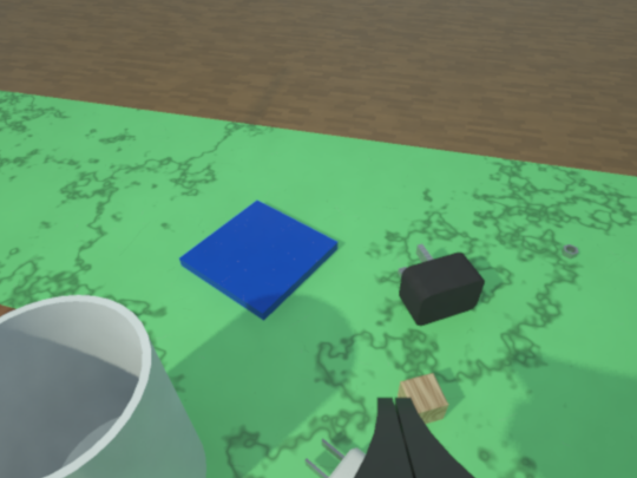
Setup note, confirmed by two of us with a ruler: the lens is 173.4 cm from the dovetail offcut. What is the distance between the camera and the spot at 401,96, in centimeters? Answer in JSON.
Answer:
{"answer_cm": 220.1}
